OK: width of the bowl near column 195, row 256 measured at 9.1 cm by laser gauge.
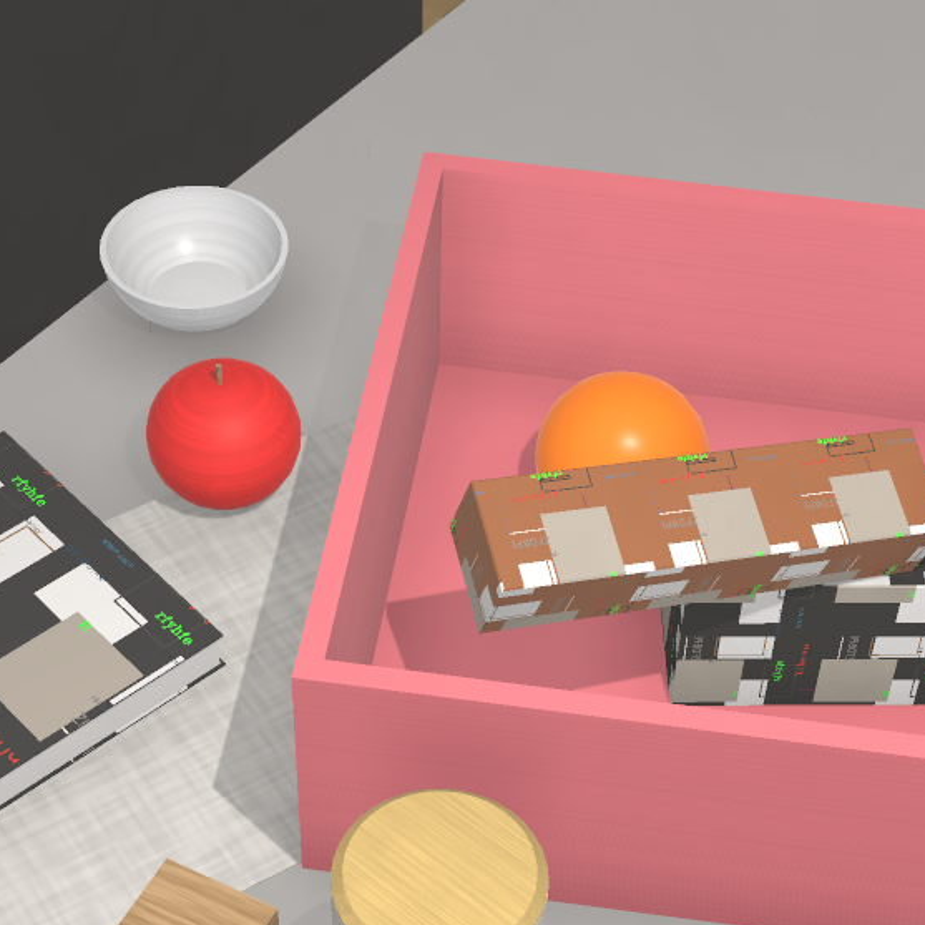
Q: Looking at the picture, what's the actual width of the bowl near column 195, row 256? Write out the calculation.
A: Real size = 9.1 cm (from the question)
So the width is 9.1 cm.
